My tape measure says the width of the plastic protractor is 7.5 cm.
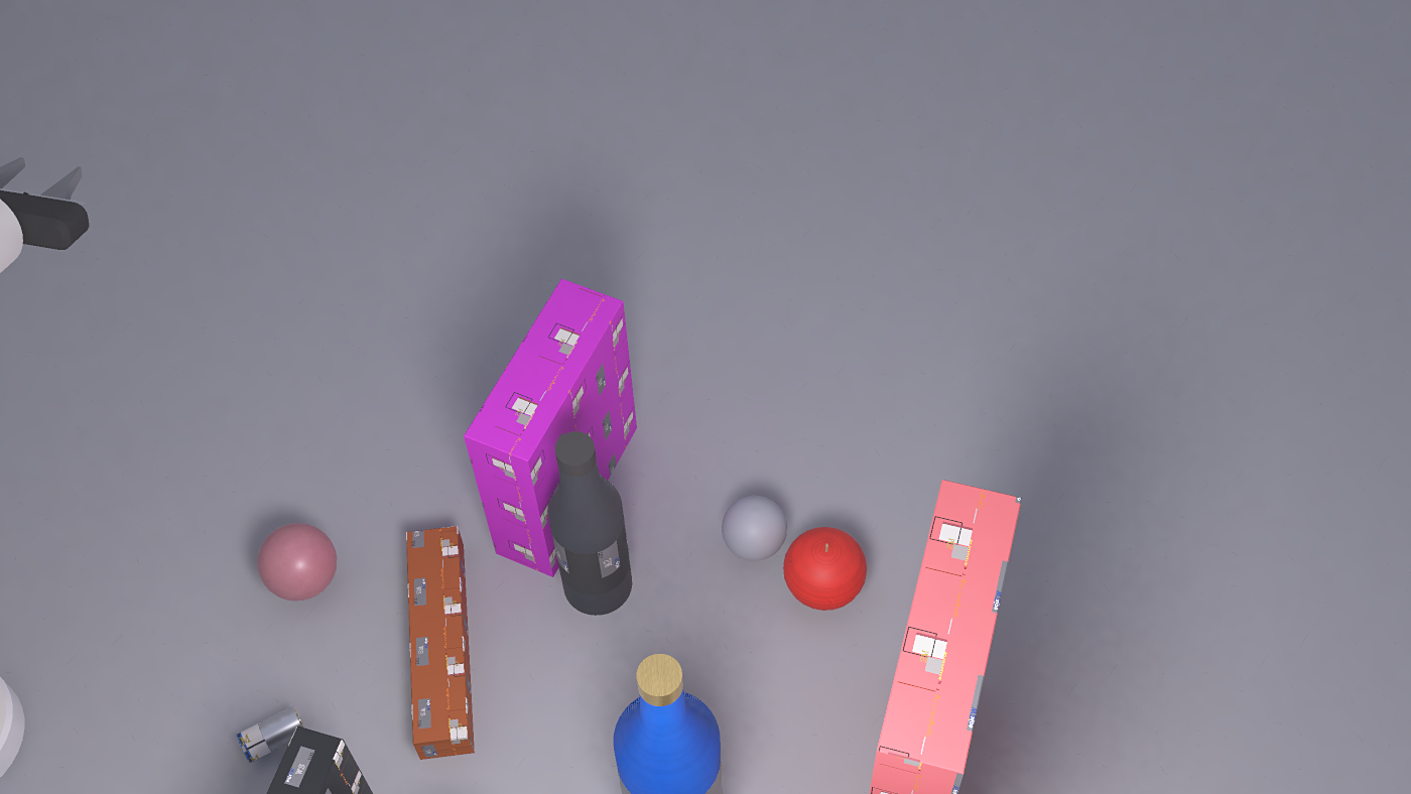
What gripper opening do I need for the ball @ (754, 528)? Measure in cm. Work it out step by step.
Depth ≈ 145.7 cm
Endpoints: (722, 528), (786, 528)
Size in pixels = 786 - 722 = 64 px
Focal length ≈ 1710 px
Physical size = depth * size in pixels / focal length = 145.7 * 64 / 1710 = 5.5 cm
